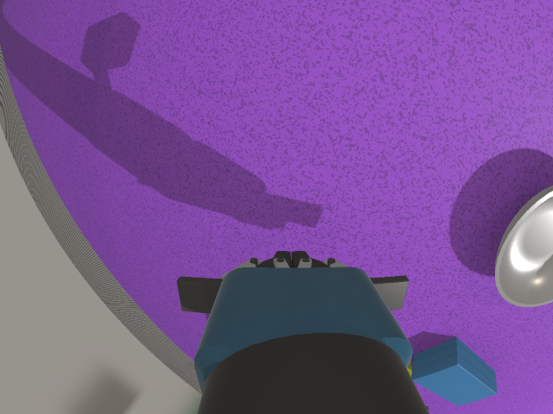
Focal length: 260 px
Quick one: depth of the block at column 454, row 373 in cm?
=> 16.5
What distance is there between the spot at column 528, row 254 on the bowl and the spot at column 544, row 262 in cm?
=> 2.1
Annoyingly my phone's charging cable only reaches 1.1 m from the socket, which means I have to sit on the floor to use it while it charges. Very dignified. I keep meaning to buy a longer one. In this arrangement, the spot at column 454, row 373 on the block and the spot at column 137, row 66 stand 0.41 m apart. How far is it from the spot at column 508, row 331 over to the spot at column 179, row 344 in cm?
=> 56.9
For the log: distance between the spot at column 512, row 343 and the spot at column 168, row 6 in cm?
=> 45.2
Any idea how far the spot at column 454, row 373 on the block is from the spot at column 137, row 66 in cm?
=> 41
